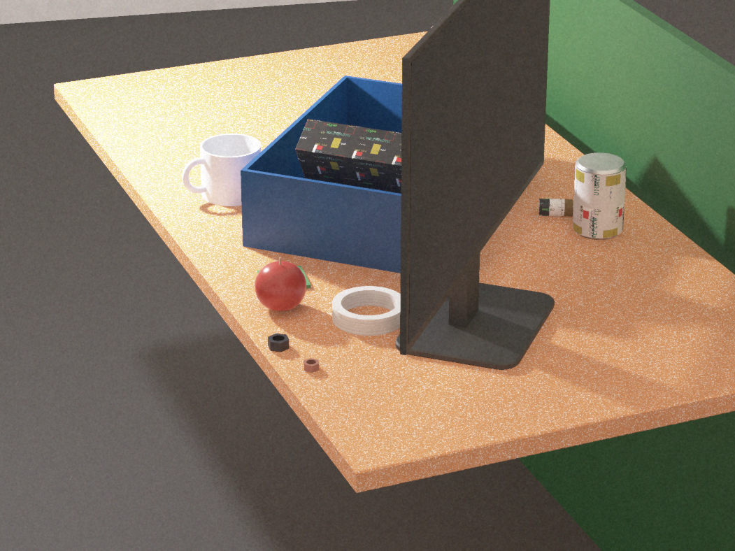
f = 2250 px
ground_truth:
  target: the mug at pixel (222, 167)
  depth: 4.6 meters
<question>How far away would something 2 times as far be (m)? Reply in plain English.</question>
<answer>Going by the figure you gave, it's 9.2m.</answer>
